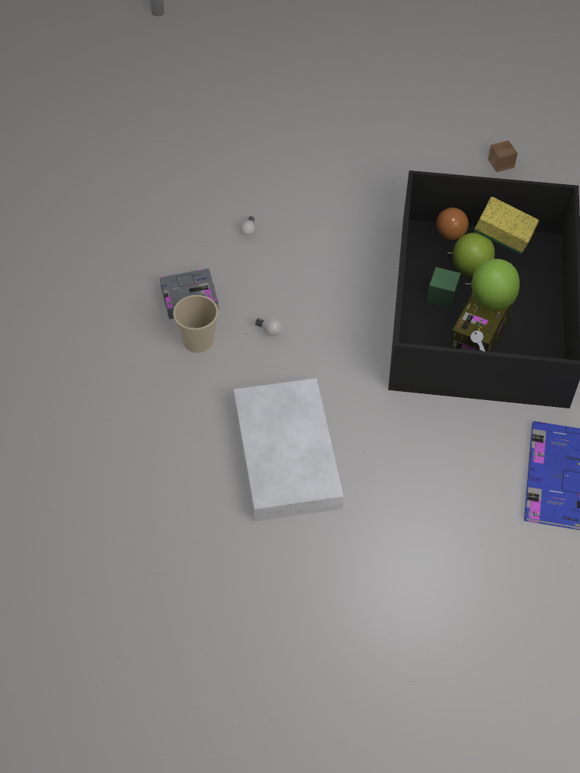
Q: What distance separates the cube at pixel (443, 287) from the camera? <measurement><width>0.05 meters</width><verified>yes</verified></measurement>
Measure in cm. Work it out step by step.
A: True size = 5.0 cm (as stated)
Edge pixels: (429, 284), (457, 291)
Size in the image = √((457 - 429)² + (291 - 284)²) = 29 px
Focal length ≈ 1160 px
Depth = focal length · true size / size in the image = 1160 · 5.0 / 29 = 200.0 cm
